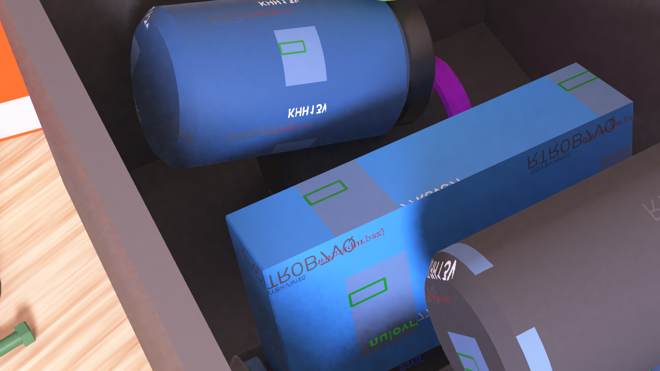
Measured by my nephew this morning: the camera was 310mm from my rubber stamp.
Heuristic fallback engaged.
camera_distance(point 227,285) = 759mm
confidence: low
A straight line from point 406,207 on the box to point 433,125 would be 54mm long.
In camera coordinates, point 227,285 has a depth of 600mm.
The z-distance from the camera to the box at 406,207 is 434mm.
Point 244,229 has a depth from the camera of 437mm.
